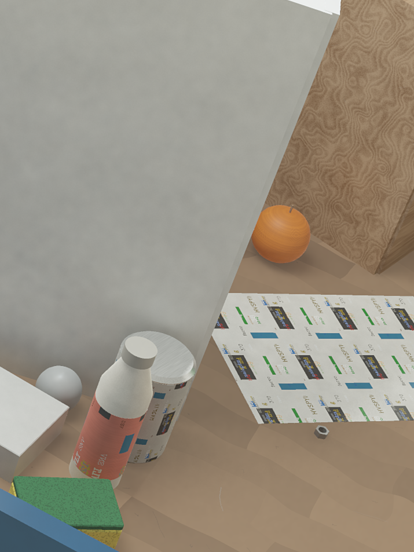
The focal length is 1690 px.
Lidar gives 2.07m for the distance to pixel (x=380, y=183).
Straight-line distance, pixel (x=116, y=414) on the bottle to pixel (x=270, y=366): 0.35m.
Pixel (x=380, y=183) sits 2.07m from the camera.
